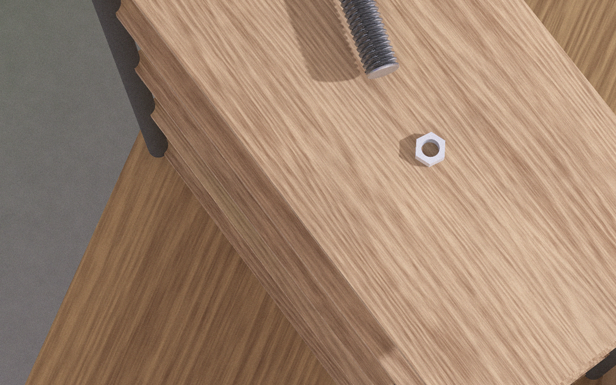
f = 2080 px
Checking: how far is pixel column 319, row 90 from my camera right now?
It's roughly 1175 mm from the lens.

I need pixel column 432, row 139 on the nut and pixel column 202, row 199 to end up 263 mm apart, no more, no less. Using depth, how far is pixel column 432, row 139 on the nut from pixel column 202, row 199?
Around 601 mm, point to point.

